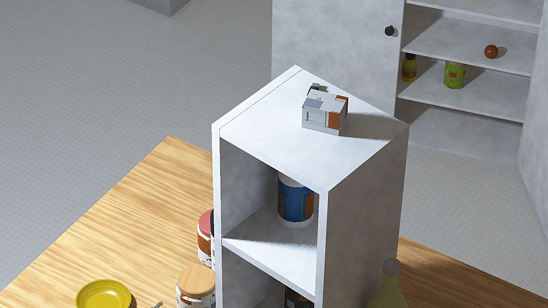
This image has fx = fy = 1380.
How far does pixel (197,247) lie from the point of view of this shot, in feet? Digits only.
9.2
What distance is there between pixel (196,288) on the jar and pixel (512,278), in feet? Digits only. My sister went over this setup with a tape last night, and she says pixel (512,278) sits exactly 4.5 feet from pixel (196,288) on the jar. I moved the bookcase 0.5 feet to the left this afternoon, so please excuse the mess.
4.5
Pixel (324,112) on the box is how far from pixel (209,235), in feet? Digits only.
1.8
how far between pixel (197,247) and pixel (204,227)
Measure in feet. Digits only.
0.4
